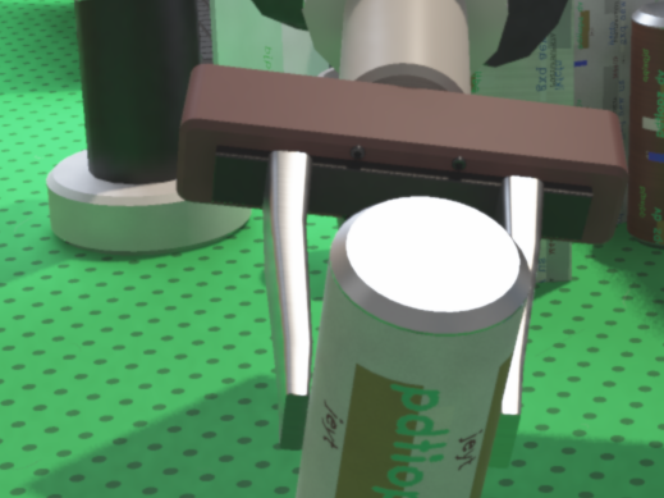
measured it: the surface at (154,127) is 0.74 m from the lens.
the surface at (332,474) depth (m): 0.36
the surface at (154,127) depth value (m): 0.74
